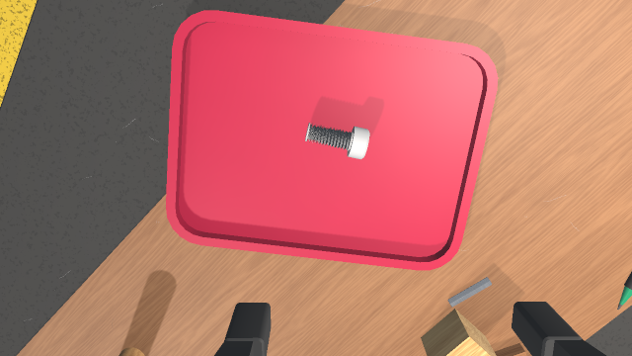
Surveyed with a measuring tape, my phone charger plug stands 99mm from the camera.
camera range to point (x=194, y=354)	456mm.
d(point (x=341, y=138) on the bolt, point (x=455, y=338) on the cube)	200mm.
